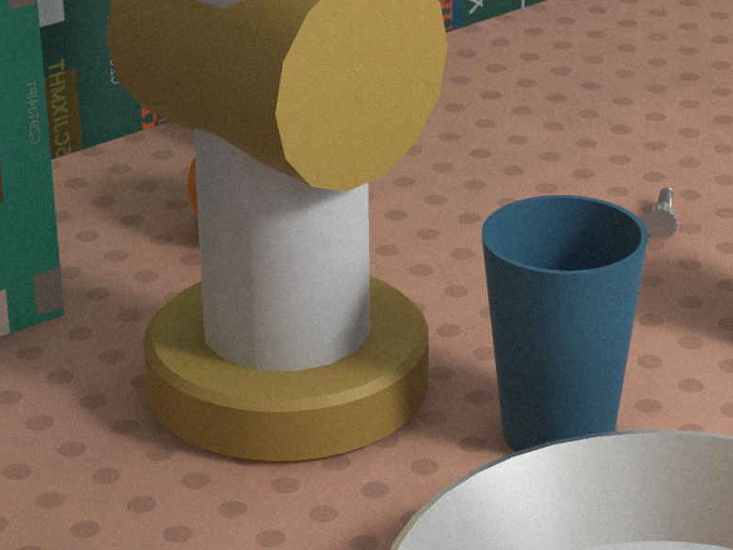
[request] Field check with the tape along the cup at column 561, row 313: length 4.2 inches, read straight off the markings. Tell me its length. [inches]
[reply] 4.2 inches
